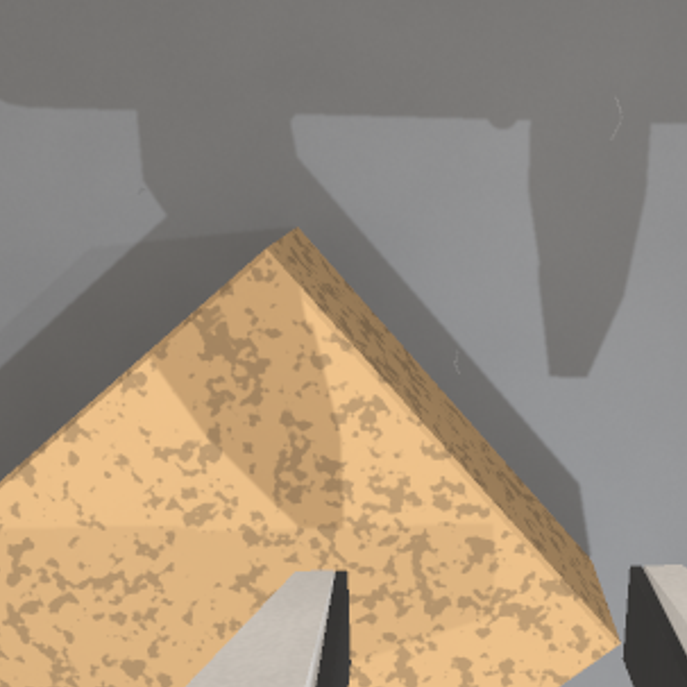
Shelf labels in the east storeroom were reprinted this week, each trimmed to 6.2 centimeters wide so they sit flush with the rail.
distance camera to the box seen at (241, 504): 13.2 centimeters
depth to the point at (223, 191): 15 centimeters
